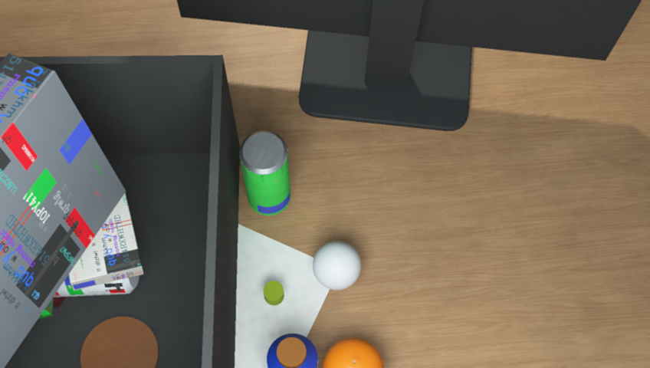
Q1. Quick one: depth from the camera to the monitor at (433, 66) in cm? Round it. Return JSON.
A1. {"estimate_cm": 111}

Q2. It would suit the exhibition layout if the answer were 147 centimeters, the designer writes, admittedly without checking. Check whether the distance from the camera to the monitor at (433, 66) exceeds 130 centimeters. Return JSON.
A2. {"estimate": false}

